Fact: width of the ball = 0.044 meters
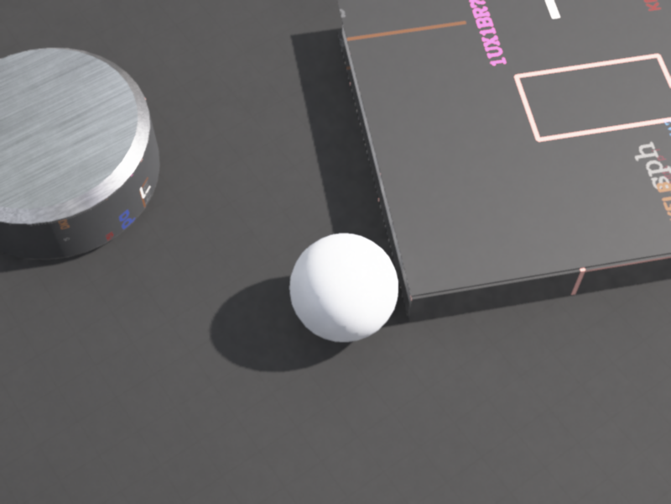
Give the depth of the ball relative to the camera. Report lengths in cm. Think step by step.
True size = 4.4 cm (your figure)
Opposite edges: (290, 287), (397, 287)
Apparent size = 397 - 290 = 107 px
Focal length ~ 1050 px
Distance = focal length * true size / apparent size = 1050 * 4.4 / 107 = 43.2 cm
